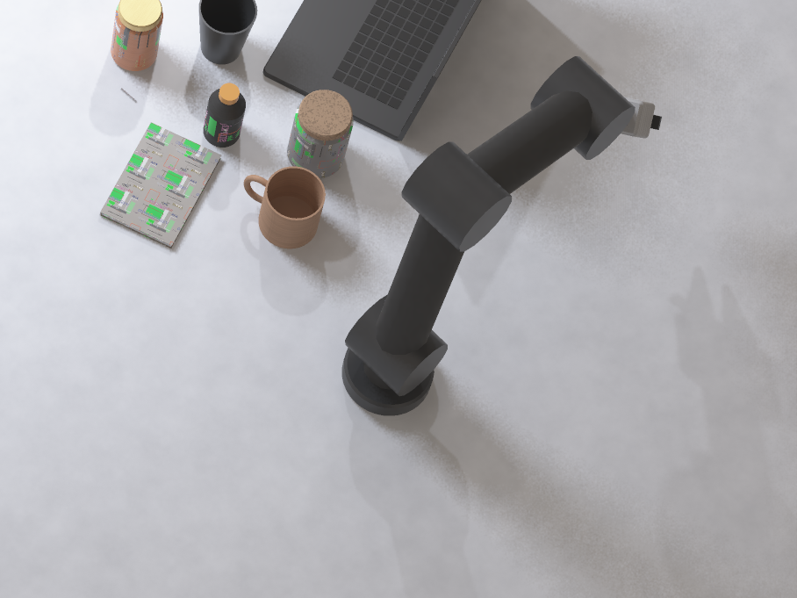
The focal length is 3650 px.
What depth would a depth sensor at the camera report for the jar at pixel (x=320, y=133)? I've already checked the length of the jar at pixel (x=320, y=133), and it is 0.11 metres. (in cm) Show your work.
Real size = 11.0 cm (as stated)
Edges: (311, 170), (331, 91)
Apparent size = sqrt((331 - 311)^2 + (170 - 91)^2) = 81 px
Distance from the camera = focal length * real size / apparent size = 3650 * 11.0 / 81 = 495.7 cm
